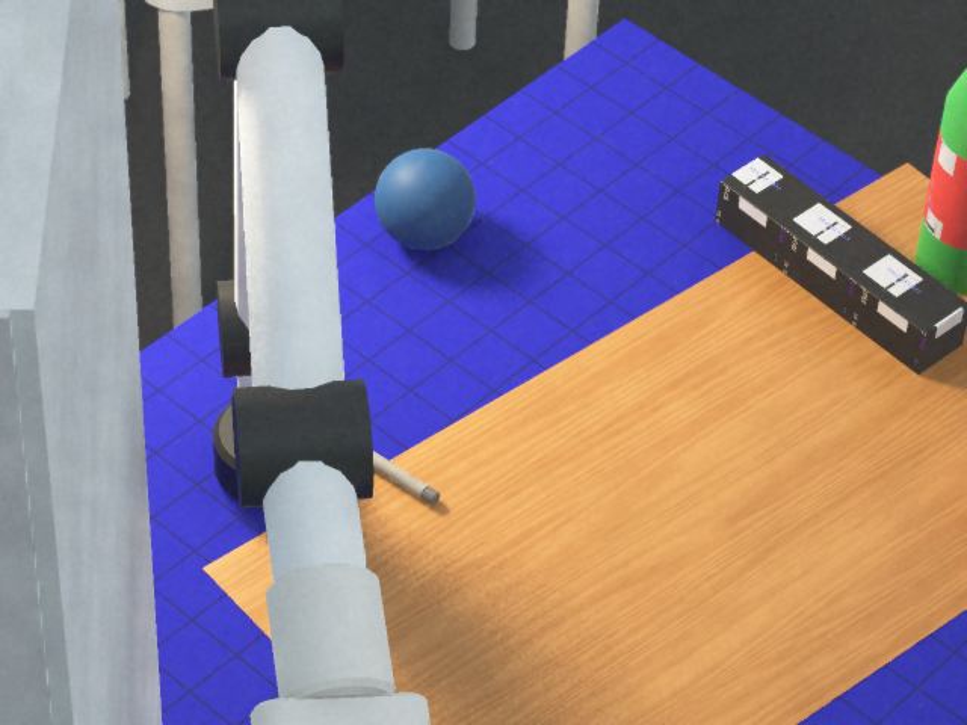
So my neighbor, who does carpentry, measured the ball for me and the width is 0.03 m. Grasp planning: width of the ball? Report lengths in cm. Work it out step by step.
Physical span ≈ 3.0 cm (as stated)
There's nothing to calculate: the width is 3.0 cm.
